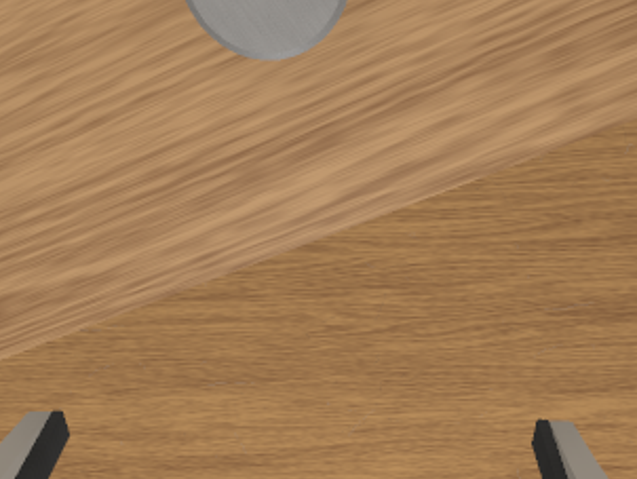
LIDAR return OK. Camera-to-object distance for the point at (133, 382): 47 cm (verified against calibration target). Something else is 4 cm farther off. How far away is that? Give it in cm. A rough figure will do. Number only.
51
